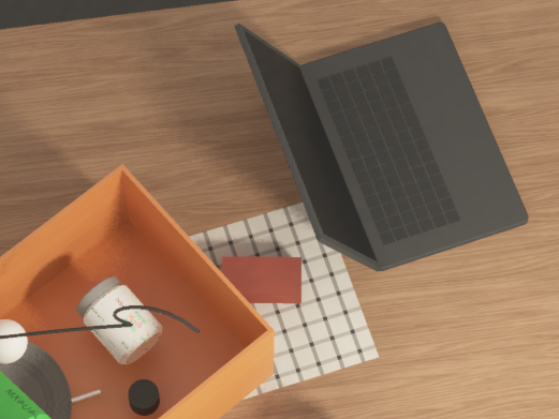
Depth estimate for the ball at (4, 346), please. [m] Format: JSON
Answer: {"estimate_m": 2.69}
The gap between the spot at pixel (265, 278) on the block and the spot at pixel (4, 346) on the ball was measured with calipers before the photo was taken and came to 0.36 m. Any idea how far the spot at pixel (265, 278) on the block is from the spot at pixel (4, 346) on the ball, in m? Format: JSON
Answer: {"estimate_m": 0.36}
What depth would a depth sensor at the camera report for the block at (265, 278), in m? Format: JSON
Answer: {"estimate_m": 2.79}
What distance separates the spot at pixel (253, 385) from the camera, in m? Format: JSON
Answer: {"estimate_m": 2.75}
